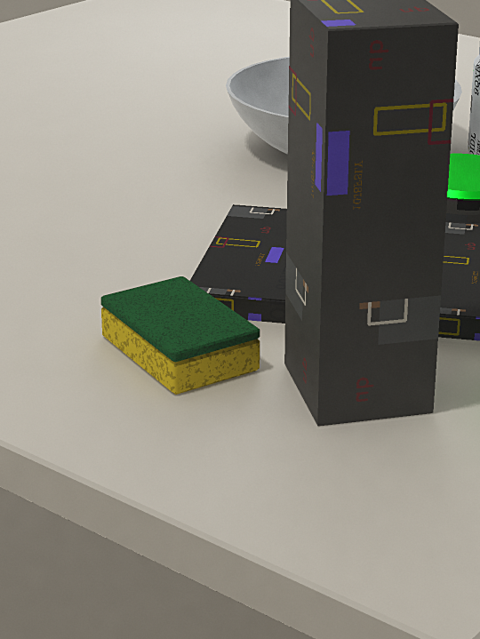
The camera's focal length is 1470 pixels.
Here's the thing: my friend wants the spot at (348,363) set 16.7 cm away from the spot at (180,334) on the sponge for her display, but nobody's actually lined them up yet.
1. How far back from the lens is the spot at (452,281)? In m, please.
0.903
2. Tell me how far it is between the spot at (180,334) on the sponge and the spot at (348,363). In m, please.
0.103
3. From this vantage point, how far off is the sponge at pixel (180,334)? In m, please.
0.811
